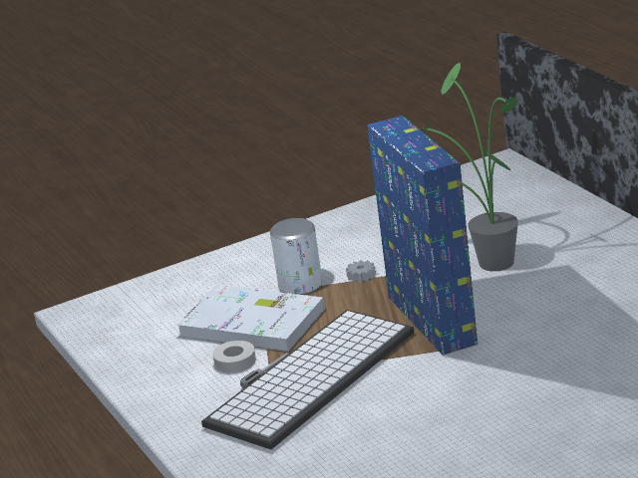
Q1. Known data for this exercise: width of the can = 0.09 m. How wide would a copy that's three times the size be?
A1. 0.27 m

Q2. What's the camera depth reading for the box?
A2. 3.16 m

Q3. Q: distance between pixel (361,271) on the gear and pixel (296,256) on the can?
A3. 0.15 m

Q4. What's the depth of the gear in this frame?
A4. 3.55 m

